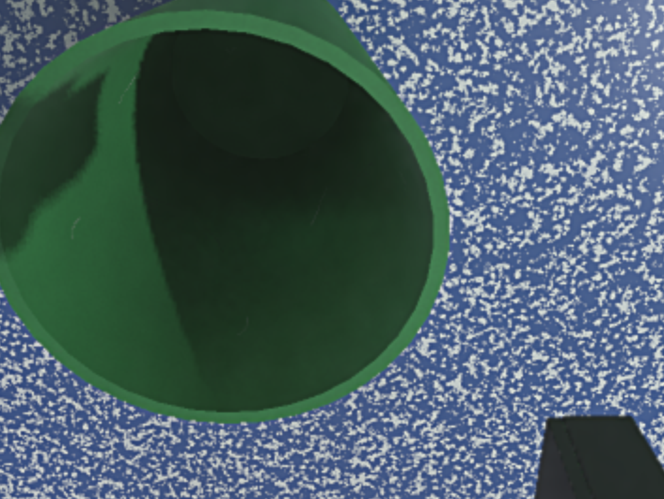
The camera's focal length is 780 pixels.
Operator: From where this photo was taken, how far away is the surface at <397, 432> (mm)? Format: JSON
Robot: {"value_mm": 308}
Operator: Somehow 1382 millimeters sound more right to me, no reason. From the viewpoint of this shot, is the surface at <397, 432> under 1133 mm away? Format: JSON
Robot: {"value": true}
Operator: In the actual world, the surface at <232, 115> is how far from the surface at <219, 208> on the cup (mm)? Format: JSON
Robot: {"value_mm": 35}
